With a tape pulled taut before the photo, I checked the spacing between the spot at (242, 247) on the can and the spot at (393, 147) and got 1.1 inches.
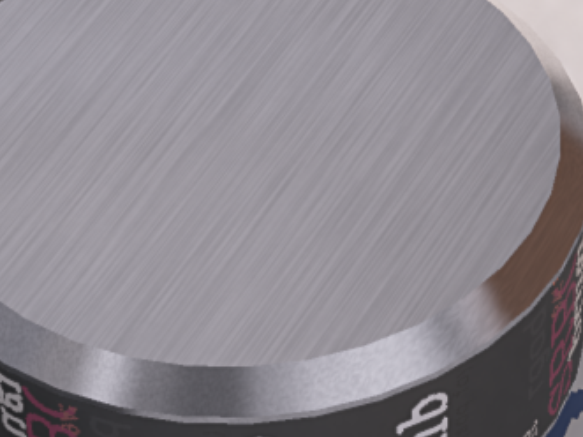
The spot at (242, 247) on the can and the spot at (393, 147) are 1.1 inches apart.
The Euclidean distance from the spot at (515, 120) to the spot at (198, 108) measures 1.7 inches.
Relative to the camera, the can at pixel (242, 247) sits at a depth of 17.6 inches.
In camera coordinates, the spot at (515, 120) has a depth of 18.3 inches.
